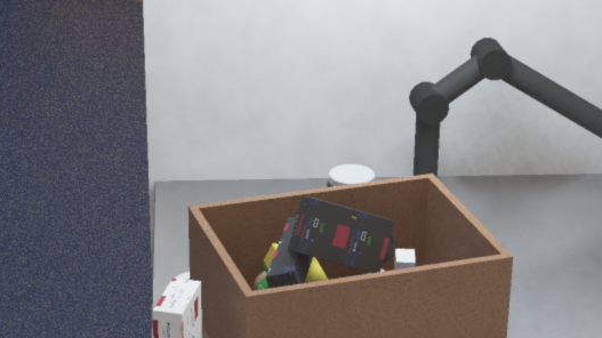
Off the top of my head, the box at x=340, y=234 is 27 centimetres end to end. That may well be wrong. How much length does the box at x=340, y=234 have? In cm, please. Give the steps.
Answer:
Distance ≈ 244.8 cm
Endpoints: (295, 222), (386, 247)
Span in pixels = sqrt((386 - 295)^2 + (247 - 222)^2) = 94 px
Focal length ≈ 1700 px
True span = distance * span in pixels / focal length = 244.8 * 94 / 1700 = 13.5 cm
